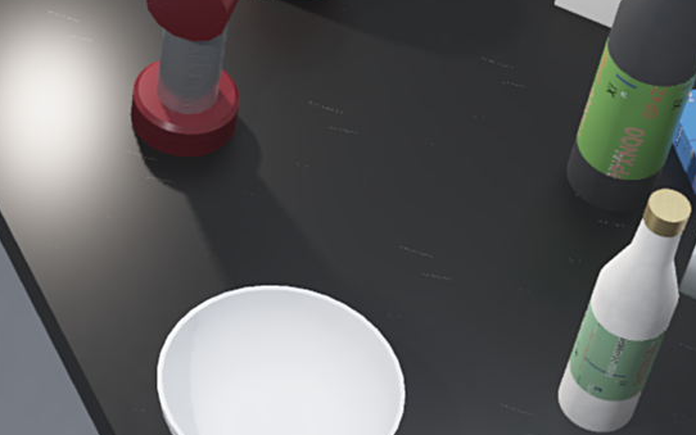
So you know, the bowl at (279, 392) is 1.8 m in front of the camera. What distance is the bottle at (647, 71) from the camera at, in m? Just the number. 1.86
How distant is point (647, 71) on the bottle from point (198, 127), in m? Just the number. 0.37
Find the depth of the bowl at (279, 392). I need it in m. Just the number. 1.8
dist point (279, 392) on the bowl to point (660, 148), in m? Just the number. 0.39
